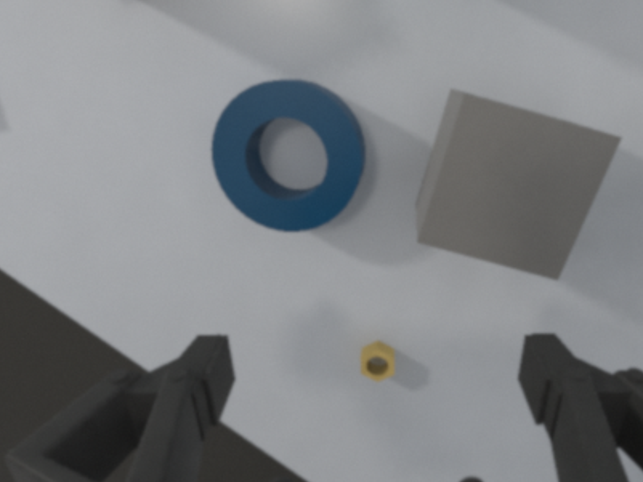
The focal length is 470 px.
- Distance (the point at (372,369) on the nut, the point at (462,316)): 0.05 m
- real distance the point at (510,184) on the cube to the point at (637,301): 0.11 m
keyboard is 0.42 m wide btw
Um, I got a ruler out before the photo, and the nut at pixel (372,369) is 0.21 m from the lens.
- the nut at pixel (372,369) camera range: 0.21 m
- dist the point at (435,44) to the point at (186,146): 0.1 m
